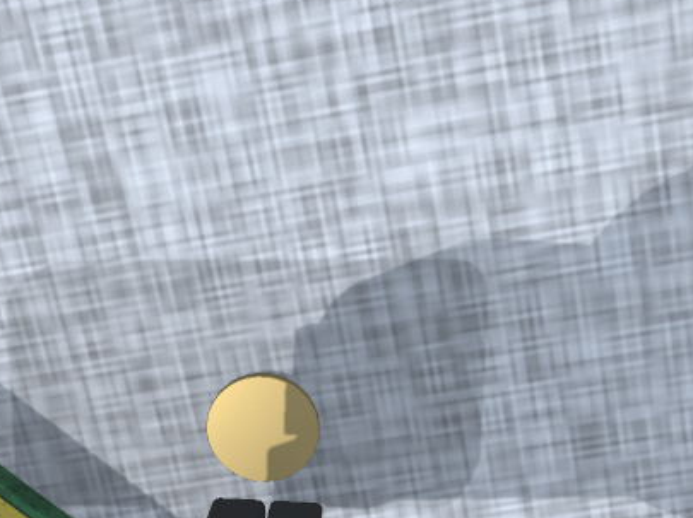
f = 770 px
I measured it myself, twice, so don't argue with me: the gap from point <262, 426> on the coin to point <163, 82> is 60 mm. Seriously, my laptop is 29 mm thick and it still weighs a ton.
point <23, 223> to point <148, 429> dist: 42 mm
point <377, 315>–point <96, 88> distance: 59 mm
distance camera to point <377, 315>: 131 mm
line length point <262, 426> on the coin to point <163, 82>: 60 mm
